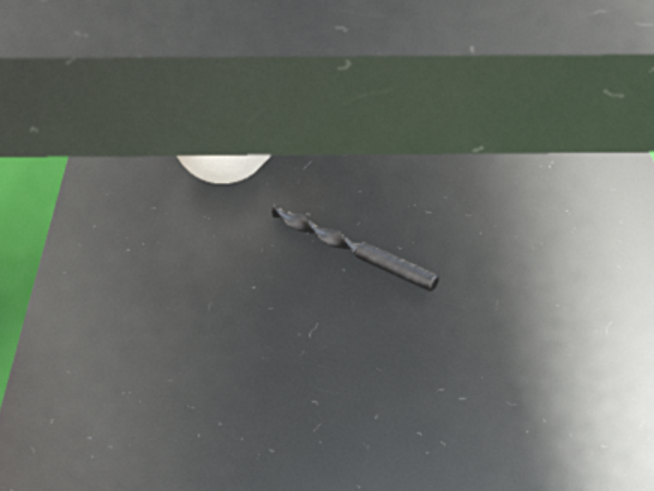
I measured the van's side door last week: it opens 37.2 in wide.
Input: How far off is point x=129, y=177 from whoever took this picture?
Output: 14.3 in
